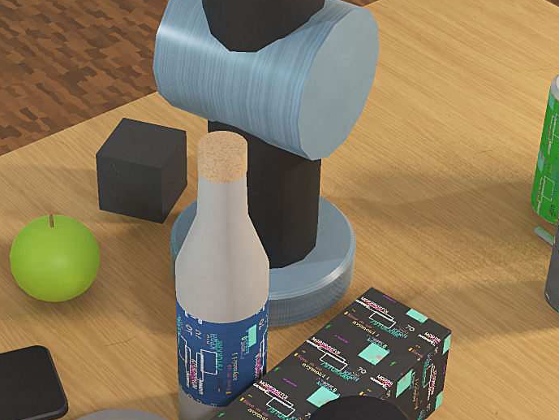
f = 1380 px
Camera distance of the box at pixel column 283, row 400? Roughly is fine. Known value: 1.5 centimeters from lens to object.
I think there's been a mix-up: it looks like 88 centimeters, not 1.5 centimeters.
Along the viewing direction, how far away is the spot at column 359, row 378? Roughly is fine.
90 centimeters.
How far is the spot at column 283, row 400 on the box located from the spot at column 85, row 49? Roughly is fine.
228 centimeters.
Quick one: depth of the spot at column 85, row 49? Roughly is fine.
307 centimeters.
